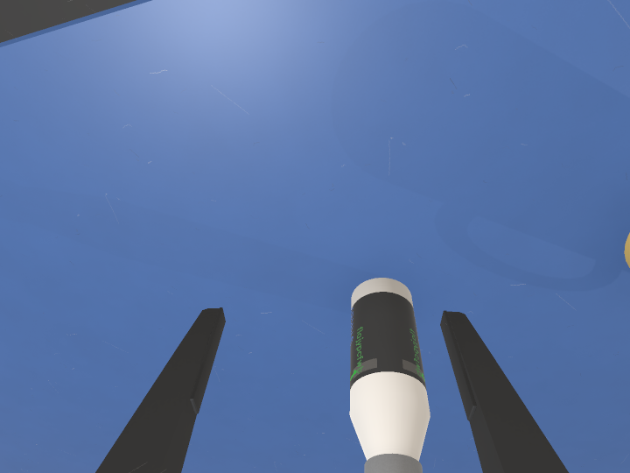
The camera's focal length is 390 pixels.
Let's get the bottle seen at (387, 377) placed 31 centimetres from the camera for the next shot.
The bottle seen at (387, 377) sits 22 centimetres from the camera.
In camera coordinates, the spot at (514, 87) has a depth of 21 centimetres.
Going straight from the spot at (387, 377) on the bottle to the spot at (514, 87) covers 17 centimetres.
